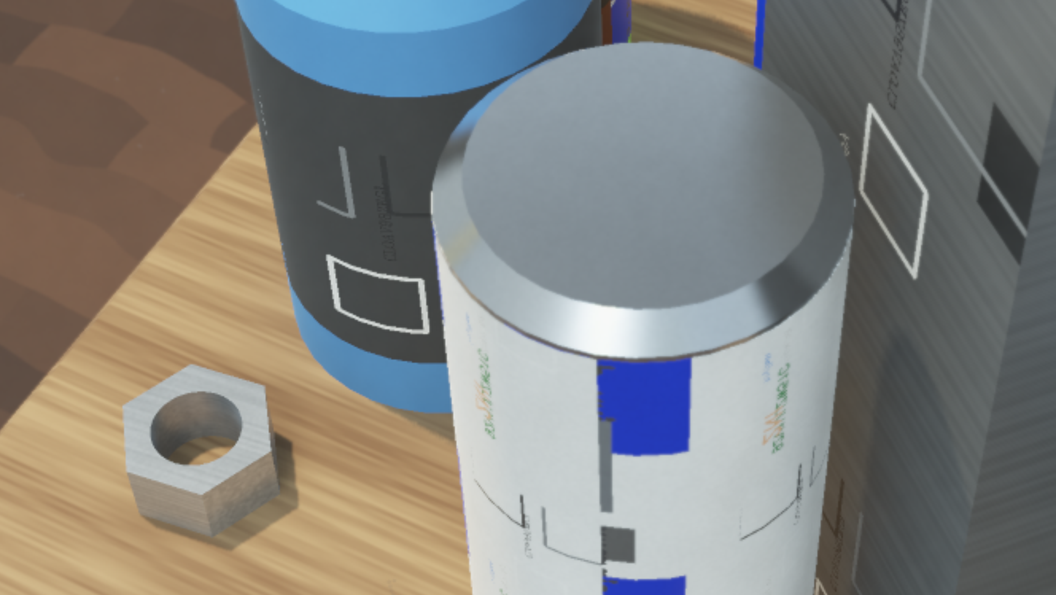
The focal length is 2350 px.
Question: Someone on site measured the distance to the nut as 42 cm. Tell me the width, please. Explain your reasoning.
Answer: Depth ≈ 42.0 cm (from the question)
Opposite edges: (126, 458), (274, 443)
Span in pixels = √((274 - 126)² + (458 - 443)²) = 149 px
Physical span = depth × span in pixels / focal length = 42.0 × 149 / 2350 = 2.7 cm
